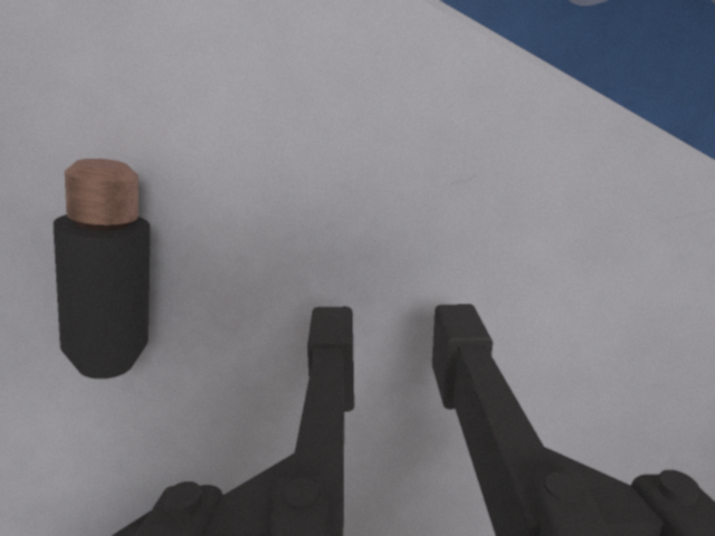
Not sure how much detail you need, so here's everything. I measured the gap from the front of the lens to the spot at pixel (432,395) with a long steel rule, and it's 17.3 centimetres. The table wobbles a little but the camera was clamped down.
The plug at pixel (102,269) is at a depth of 12.9 centimetres.
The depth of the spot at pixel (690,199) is 14.9 centimetres.
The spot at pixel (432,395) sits 17.3 centimetres from the camera.
